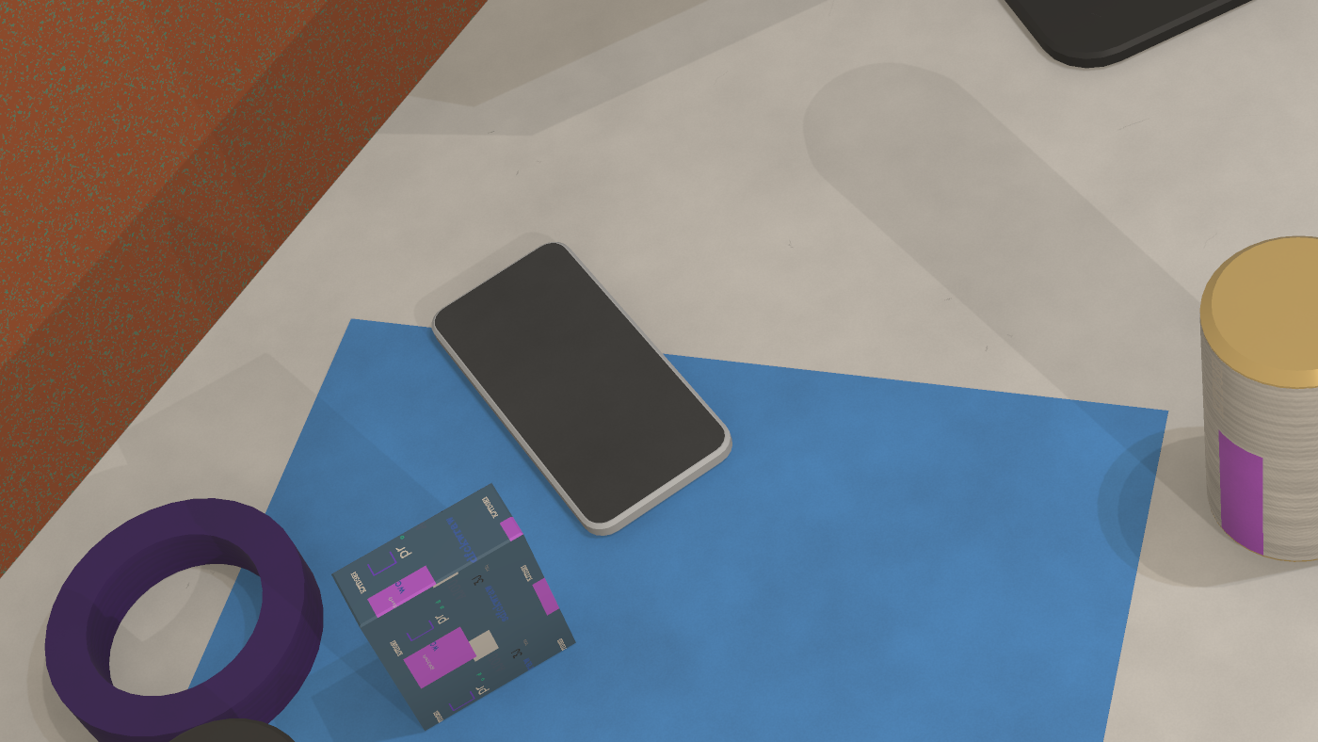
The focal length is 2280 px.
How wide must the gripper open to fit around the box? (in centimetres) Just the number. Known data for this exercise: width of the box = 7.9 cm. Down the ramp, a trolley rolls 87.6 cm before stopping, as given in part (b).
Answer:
7.9
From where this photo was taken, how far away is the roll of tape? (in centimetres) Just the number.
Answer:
111.2
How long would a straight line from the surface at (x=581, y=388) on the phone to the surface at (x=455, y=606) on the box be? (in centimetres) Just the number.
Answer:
17.5
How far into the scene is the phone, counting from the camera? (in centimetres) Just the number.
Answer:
112.7
